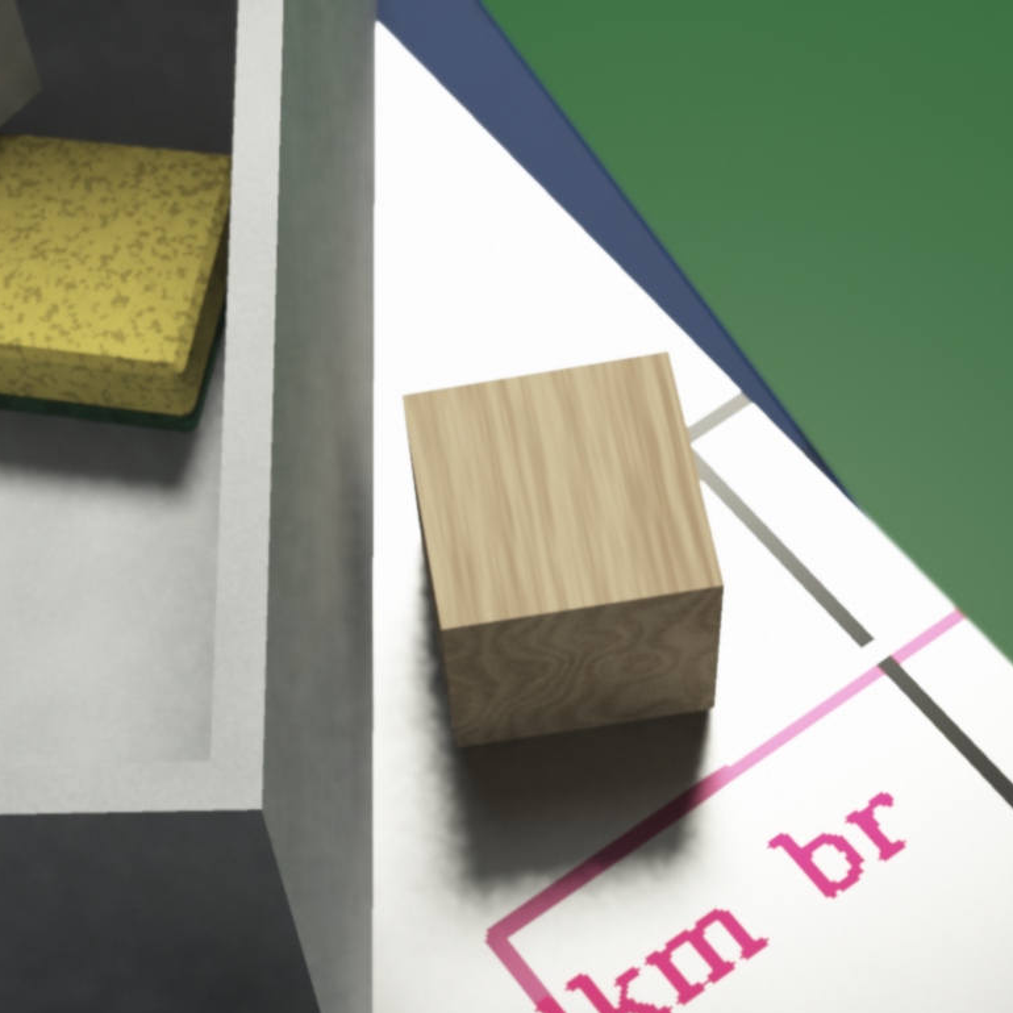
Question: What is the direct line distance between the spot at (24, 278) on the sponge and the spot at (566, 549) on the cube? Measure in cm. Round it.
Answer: Roughly 14 centimeters.

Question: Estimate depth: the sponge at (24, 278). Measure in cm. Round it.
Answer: It's roughly 54 centimeters from the lens.

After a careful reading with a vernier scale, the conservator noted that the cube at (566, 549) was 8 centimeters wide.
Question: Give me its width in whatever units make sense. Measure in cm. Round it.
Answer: 8 centimeters, going by the figure you gave.

